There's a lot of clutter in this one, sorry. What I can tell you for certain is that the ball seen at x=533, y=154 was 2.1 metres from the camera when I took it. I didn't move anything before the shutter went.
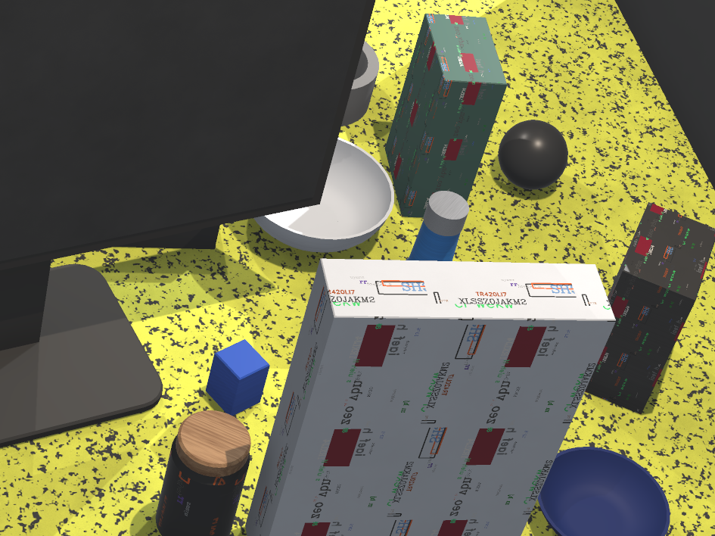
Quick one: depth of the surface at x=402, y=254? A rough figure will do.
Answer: About 2 metres
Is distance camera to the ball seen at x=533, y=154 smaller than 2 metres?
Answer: No
